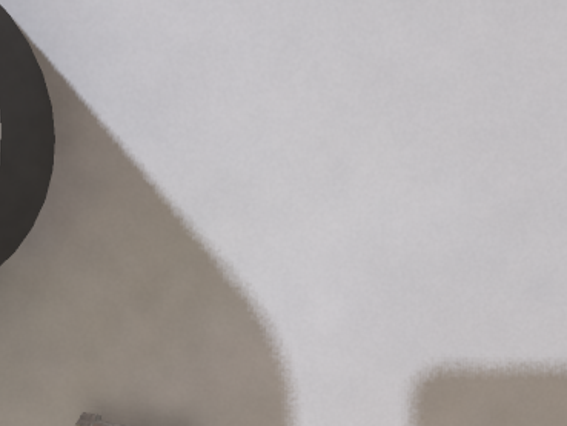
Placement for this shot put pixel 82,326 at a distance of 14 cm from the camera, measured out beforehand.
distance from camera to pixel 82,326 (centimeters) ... 14
